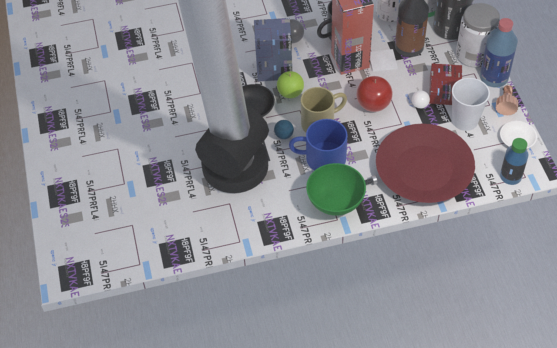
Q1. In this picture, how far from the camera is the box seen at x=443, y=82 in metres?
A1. 2.18 m

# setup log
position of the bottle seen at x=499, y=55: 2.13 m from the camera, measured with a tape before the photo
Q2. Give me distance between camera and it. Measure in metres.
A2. 2.13 m

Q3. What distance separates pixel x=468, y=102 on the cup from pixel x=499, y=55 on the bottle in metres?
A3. 0.12 m

